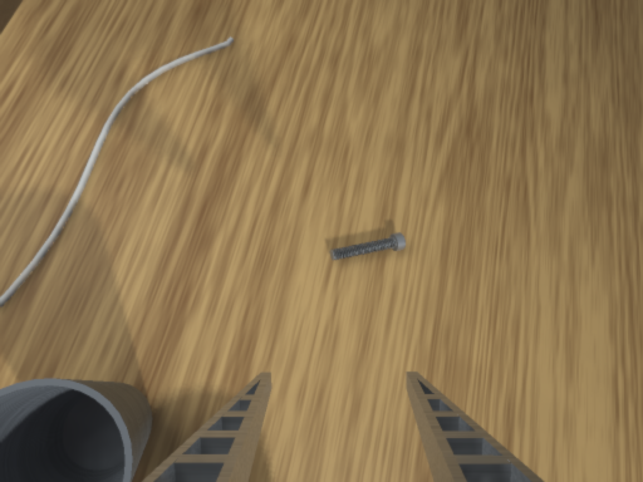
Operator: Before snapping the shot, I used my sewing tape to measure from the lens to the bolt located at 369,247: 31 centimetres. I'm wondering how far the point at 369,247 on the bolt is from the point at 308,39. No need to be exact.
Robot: It comes to 22 centimetres.
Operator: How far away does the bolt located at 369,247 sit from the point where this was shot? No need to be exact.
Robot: 31 centimetres, going by the figure you gave.
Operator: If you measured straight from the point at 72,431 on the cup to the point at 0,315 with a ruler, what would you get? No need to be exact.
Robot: I get 9 centimetres.
